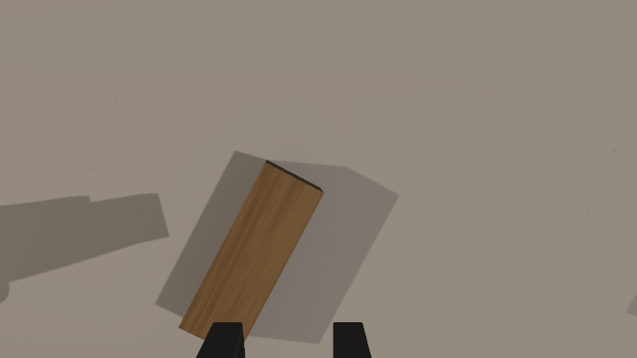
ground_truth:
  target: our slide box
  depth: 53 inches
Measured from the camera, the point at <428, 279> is 10 inches away.
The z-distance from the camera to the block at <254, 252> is 9 inches.
